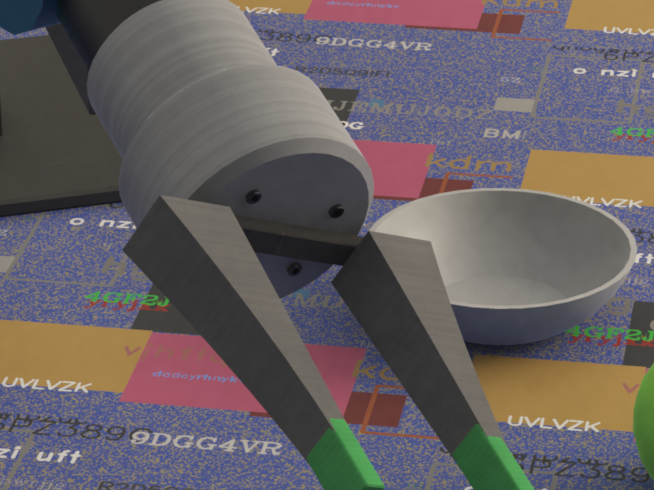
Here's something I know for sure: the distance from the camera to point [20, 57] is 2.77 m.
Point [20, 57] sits 2.77 m from the camera.
